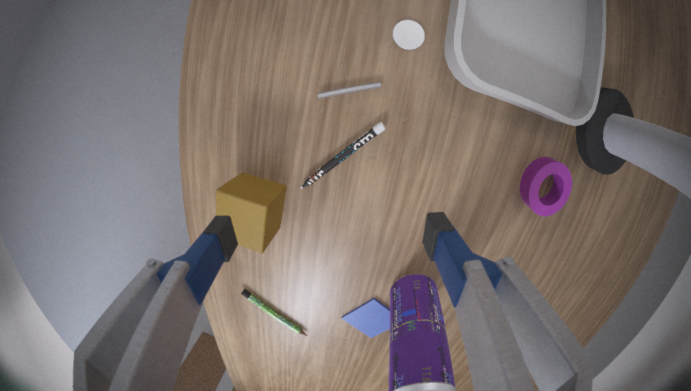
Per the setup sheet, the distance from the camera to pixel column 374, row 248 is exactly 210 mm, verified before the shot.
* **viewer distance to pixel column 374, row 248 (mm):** 210
